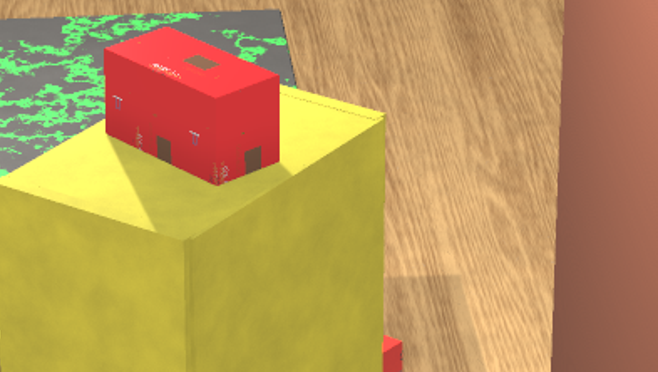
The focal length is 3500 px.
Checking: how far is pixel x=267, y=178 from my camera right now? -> 276 cm
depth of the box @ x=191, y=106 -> 274 cm
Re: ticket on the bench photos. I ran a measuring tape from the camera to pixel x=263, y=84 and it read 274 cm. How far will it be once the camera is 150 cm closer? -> 124 cm
